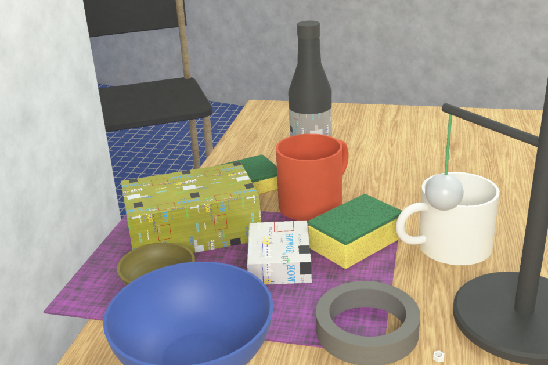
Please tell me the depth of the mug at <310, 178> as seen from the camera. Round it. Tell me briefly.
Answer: The distance from the camera to the mug at <310, 178> is 85 cm.
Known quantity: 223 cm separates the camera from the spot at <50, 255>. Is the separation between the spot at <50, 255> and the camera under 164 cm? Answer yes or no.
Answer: no
